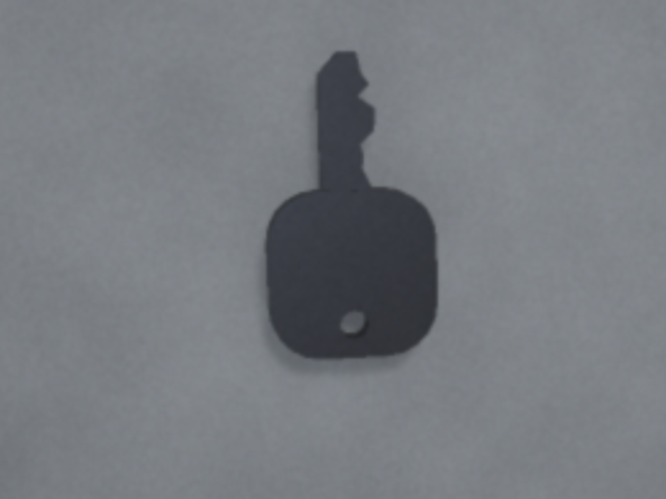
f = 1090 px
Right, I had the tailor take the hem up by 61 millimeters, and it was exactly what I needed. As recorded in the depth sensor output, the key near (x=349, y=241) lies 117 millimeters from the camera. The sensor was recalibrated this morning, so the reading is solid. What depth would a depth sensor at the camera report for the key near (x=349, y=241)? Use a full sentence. The range from the camera to the key near (x=349, y=241) is 117 millimeters.
